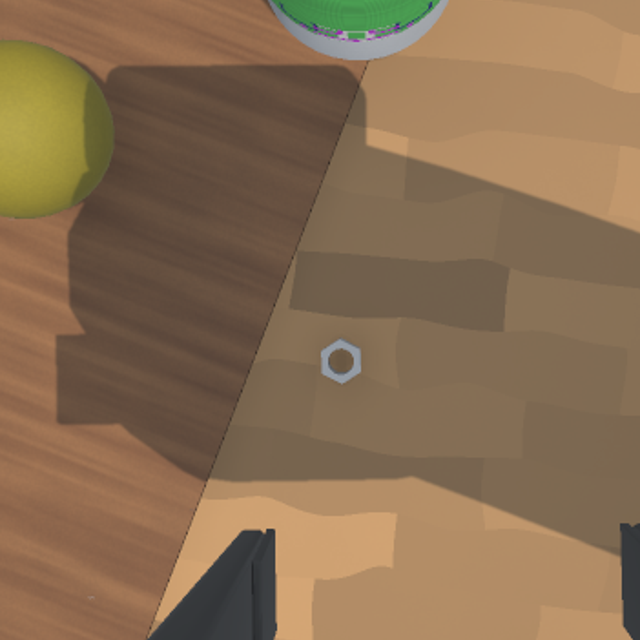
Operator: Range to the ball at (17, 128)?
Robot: Around 156mm.
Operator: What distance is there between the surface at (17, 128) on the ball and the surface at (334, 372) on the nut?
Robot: Straight line: 90mm.
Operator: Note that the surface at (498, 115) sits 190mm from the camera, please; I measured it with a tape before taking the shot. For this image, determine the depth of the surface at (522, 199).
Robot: The depth is 191mm.
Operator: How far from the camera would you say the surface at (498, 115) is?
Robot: The depth is 190mm.
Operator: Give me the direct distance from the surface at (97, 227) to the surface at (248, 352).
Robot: I get 51mm.
